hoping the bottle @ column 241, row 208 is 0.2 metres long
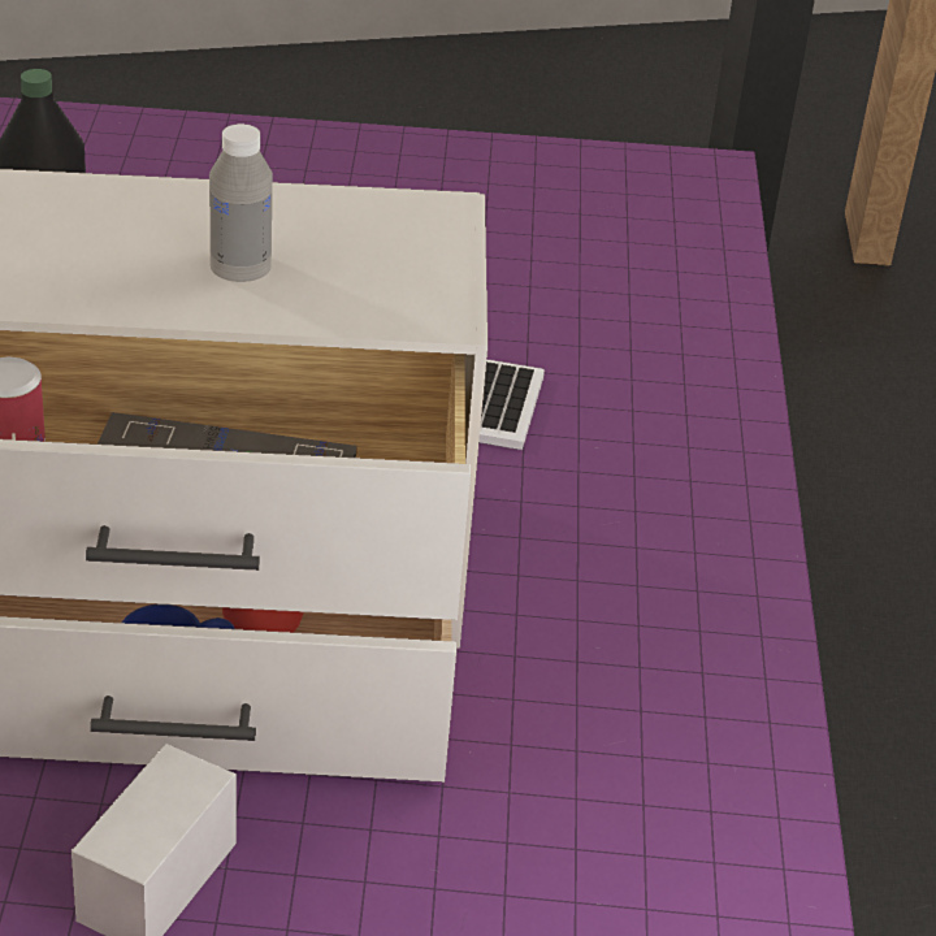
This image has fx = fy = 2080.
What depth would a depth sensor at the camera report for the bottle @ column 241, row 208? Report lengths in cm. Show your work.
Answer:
Physical size ~ 13.1 cm
Endpoints: (241, 125), (241, 281)
Size in pixels = 281 - 125 = 156 px
Distance from the camera = focal length * physical size / size in pixels = 2080 * 13.1 / 156 = 174.7 cm
